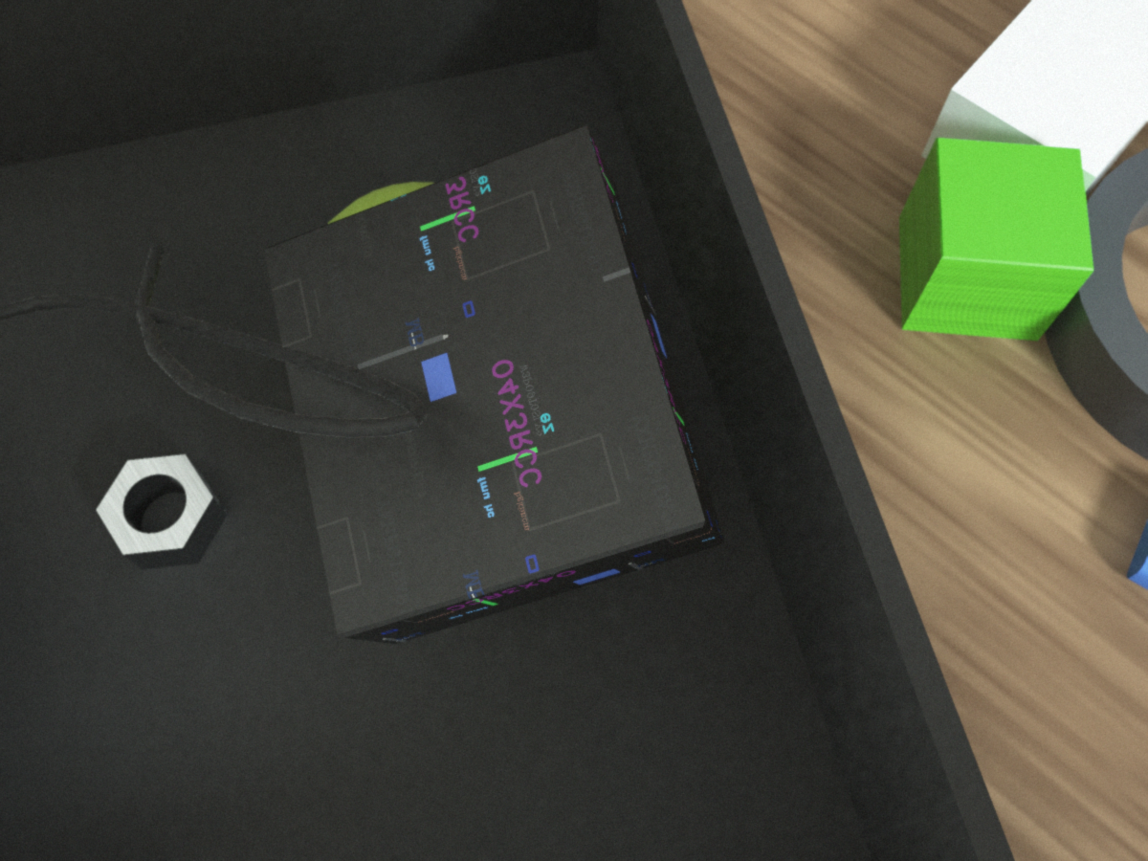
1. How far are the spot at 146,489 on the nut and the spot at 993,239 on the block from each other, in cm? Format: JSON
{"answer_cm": 23.2}
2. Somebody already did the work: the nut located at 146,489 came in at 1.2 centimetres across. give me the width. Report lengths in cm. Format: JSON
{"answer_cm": 1.2}
